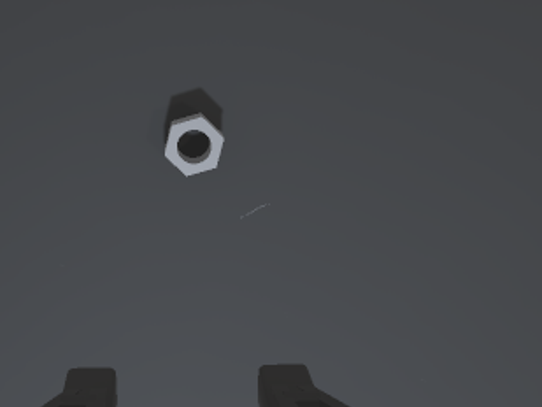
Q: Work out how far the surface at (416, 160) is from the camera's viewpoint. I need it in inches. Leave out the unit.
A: 13.4
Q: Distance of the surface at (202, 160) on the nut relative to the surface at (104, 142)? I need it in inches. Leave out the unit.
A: 2
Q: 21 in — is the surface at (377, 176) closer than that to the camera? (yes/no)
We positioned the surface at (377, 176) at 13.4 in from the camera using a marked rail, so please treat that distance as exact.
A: yes
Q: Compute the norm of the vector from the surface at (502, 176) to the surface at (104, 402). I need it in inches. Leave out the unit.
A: 11.3
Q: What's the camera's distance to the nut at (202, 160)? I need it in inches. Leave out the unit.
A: 12.3
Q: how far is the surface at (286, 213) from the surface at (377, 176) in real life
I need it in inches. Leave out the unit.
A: 1.9
